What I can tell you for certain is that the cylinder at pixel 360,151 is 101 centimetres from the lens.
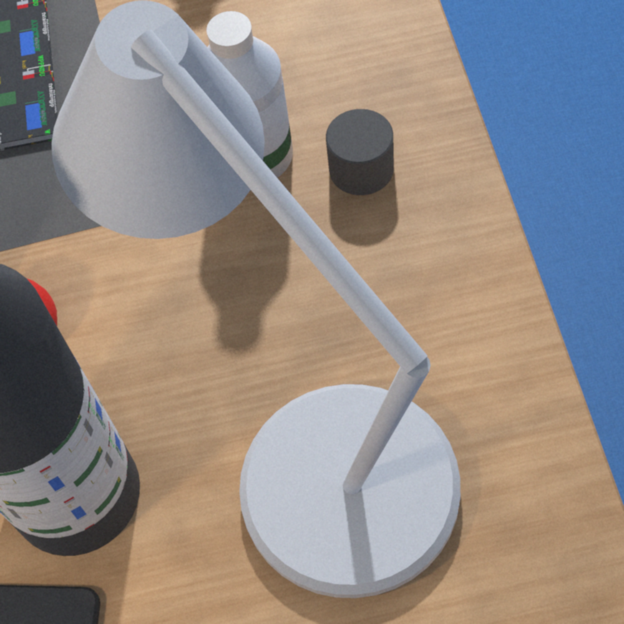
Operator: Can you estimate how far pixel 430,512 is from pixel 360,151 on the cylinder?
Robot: Straight line: 32 centimetres.
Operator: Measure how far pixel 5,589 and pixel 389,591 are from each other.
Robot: 29 centimetres
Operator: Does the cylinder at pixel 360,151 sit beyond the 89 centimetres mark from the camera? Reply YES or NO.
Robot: YES
